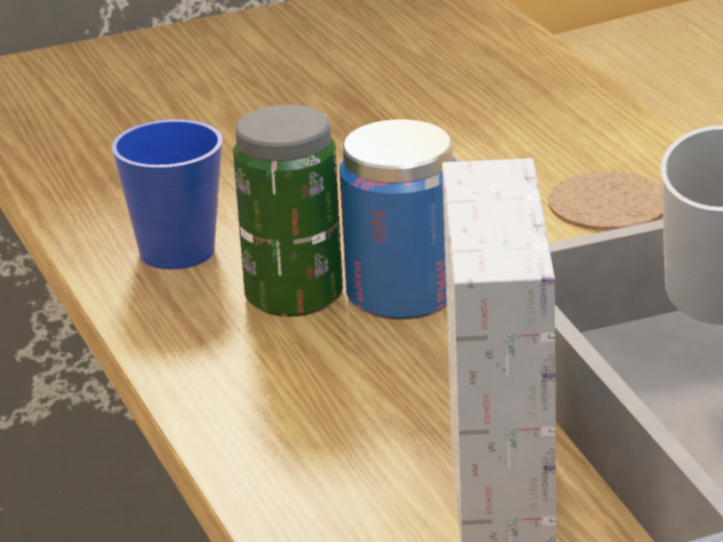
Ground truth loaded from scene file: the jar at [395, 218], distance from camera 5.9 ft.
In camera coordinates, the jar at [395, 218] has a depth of 5.9 ft.
